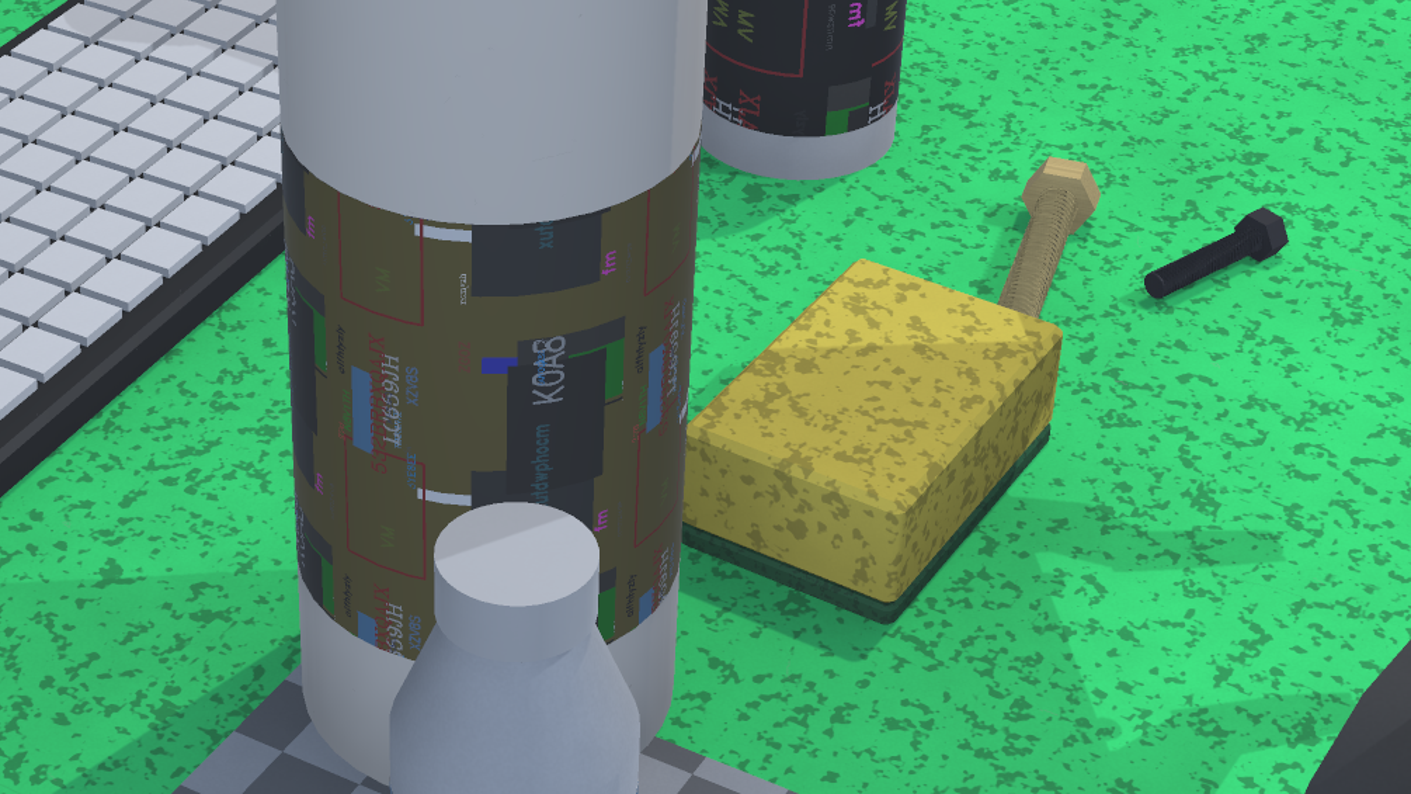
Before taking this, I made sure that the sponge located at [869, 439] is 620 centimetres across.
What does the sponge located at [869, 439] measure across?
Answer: That 620 centimetres doesn't fit this picture. I'd estimate 6.9 centimetres.
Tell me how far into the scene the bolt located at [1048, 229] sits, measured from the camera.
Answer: 86.7 centimetres, roughly.
